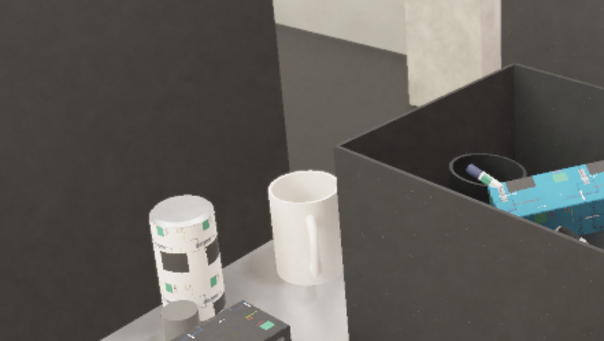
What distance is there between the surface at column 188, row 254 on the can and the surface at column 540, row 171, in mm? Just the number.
383

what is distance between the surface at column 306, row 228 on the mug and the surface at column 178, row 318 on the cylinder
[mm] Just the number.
168

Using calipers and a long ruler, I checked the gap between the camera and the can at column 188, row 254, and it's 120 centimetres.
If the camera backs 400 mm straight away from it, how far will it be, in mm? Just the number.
1600

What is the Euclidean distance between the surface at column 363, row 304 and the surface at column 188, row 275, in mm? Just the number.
197

